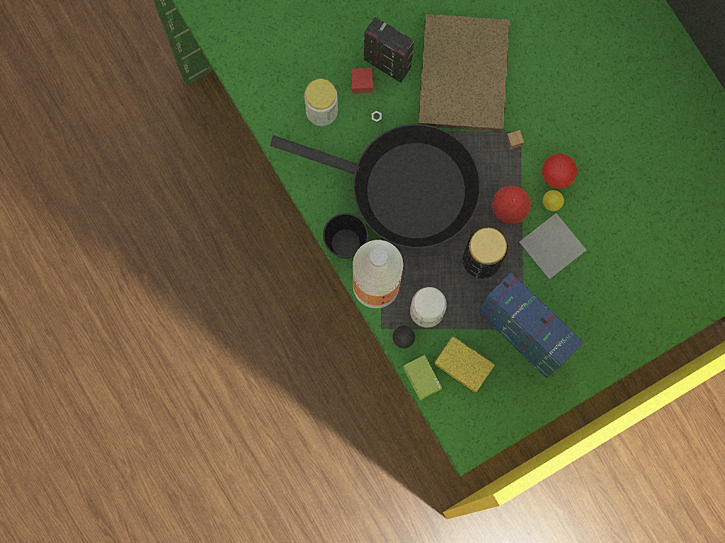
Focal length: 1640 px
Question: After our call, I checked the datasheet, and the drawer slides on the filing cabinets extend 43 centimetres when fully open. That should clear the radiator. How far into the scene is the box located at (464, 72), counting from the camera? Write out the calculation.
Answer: Actual span ≈ 16.0 cm
Edge pixels: (422, 70), (505, 75)
Apparent span = √((505 - 422)² + (75 - 70)²) = 83 px
Distance from the camera = focal length · actual span / apparent span = 1640 · 16.0 / 83 = 316.1 cm
